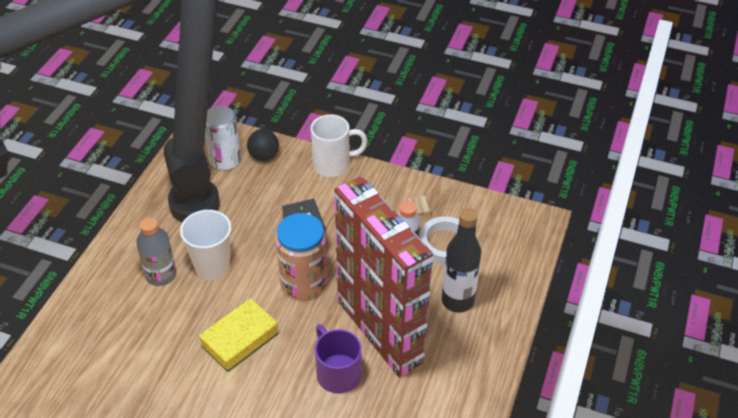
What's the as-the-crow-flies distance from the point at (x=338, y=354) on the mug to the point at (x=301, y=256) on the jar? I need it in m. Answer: 0.18 m
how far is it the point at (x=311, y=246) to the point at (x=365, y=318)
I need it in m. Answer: 0.15 m
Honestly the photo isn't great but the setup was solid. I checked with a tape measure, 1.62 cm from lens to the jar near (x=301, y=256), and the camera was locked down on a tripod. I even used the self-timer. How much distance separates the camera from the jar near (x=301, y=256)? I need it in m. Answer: It looks closer to 1.62 m, so I'd double-check that 1.62 cm.
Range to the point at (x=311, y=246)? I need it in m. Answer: 1.61 m
